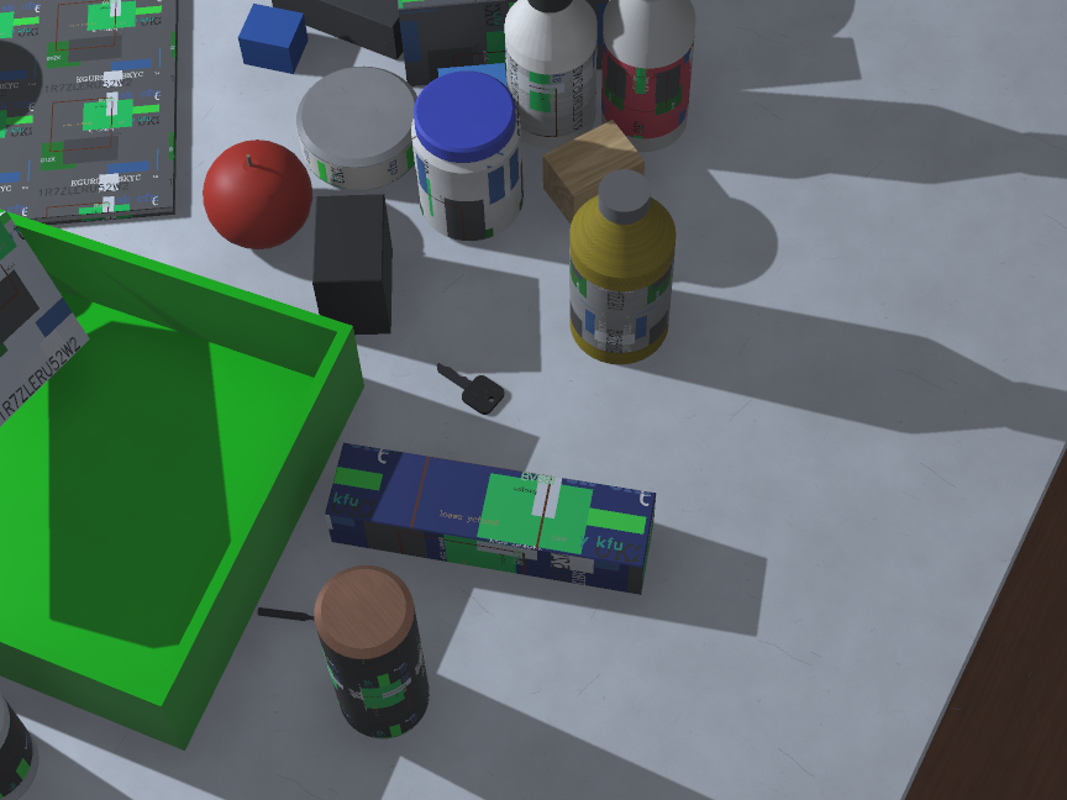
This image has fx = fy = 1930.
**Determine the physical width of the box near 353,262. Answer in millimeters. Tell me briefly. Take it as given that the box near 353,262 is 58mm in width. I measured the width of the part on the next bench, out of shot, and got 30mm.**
58mm wide.

